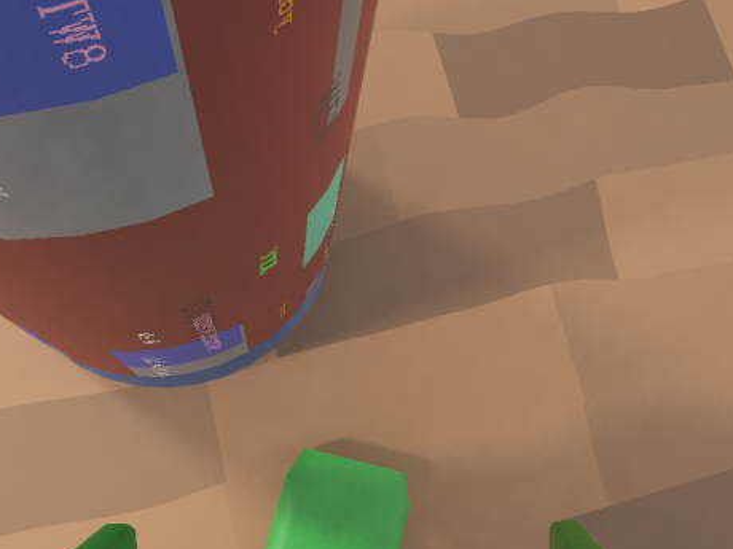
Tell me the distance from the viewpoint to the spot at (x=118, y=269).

0.079 m

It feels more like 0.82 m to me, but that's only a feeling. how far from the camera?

0.079 m

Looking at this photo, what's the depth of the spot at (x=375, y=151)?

0.177 m

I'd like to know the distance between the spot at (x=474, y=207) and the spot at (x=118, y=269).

0.111 m

